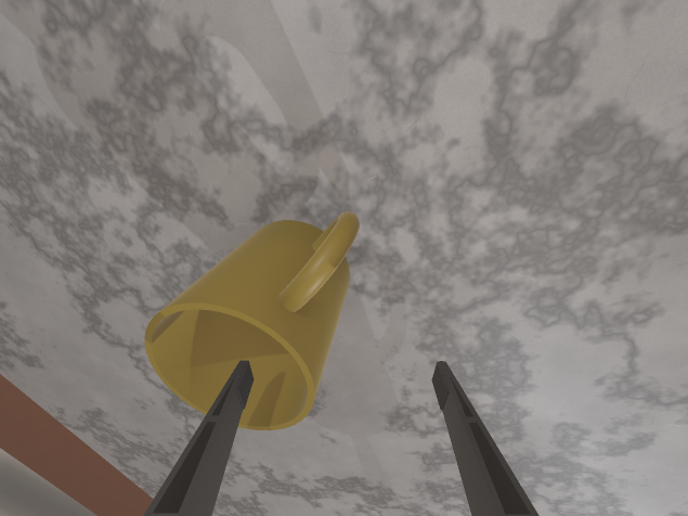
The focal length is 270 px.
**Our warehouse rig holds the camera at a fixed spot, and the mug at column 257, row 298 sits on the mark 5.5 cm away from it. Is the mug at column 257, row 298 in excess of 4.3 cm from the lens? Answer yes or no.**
Yes

